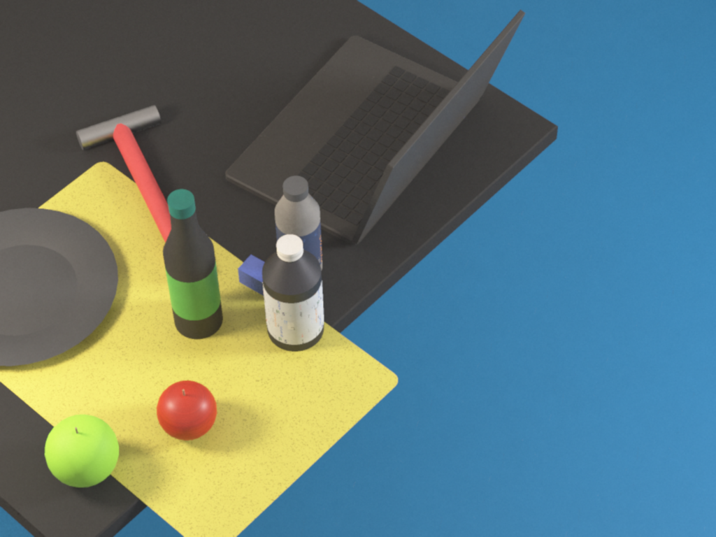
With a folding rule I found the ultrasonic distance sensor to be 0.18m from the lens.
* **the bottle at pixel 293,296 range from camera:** 2m.
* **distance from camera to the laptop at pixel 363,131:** 2.29m.
